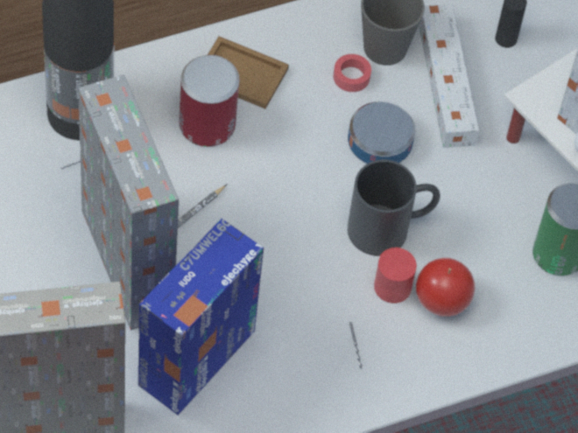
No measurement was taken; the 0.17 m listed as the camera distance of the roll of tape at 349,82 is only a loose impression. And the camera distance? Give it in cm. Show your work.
Actual size ≈ 4.8 cm
Endpoints: (333, 69), (370, 76)
Size in pixels = √((370 − 333)² + (76 − 69)²) = 38 px
Focal length ≈ 2190 px
Depth = focal length × actual size / size in pixels = 2190 × 4.8 / 38 = 276.6 cm
